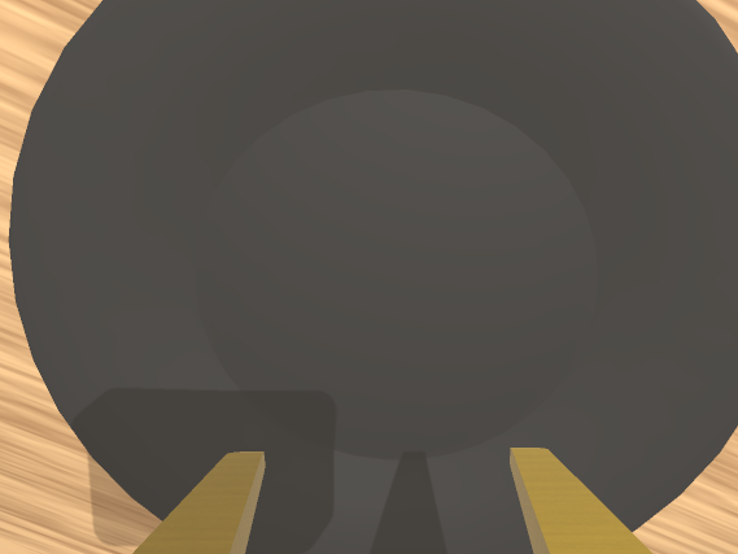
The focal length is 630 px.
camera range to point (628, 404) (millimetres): 197
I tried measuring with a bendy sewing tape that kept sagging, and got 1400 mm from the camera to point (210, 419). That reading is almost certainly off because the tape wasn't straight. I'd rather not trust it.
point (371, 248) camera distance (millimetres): 190
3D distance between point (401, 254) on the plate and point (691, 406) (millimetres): 100
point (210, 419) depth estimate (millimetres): 212
